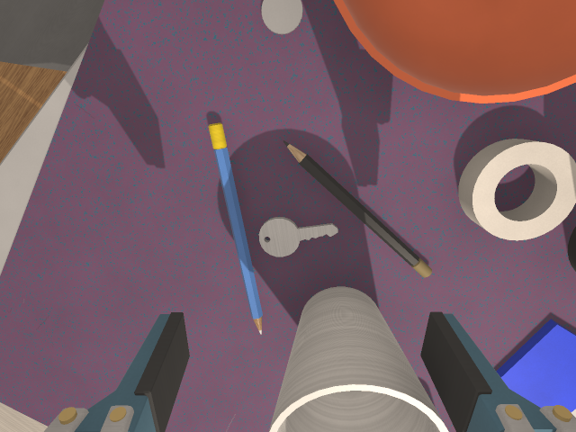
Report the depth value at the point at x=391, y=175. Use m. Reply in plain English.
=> The camera sees the point at x=391, y=175 at a depth of 0.204 metres.
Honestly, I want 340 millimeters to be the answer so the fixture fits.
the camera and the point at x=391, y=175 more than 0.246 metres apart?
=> no
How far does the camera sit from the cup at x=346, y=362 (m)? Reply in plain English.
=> The cup at x=346, y=362 sits 0.147 metres from the camera.
